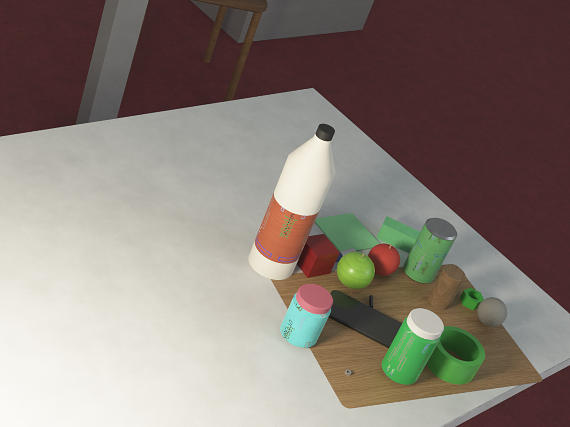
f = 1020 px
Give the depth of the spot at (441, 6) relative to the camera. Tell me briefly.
Maybe 5.17 meters.

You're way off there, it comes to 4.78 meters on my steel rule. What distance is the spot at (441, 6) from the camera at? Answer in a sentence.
That's 4.78 meters.

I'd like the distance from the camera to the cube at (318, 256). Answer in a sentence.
The depth is 1.74 meters.

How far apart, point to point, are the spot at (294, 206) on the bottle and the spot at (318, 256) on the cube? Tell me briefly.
0.13 meters

